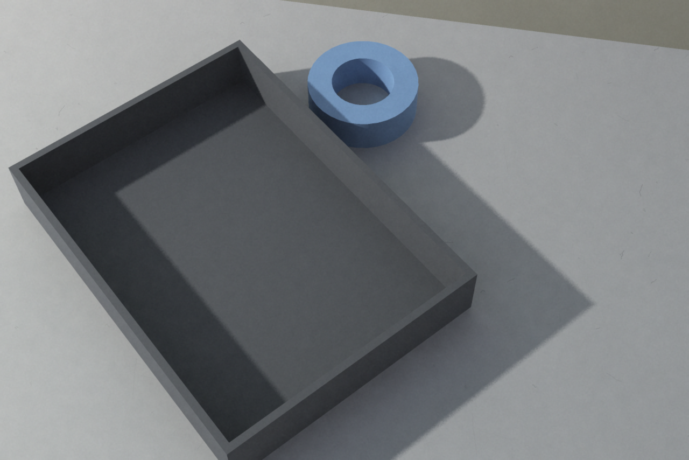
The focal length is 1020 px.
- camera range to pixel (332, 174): 0.51 m
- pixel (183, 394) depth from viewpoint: 0.41 m
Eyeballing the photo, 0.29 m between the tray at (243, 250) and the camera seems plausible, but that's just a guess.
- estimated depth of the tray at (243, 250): 0.48 m
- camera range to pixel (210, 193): 0.5 m
